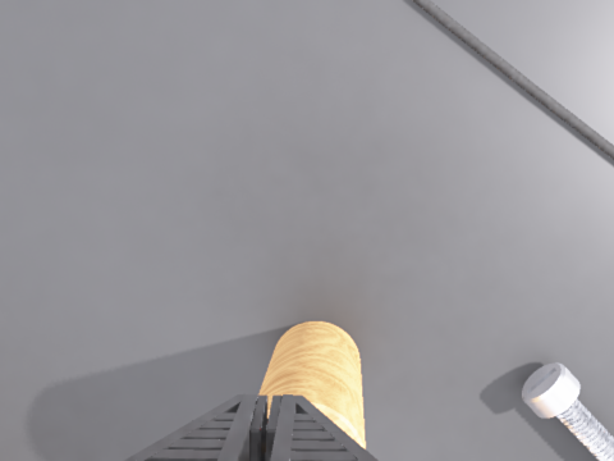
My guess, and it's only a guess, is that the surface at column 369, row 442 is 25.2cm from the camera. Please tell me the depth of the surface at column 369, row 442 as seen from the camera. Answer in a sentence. The camera is separated from the surface at column 369, row 442 by 28.8cm.
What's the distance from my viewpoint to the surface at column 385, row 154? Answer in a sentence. The surface at column 385, row 154 sits 26.9cm from the camera.
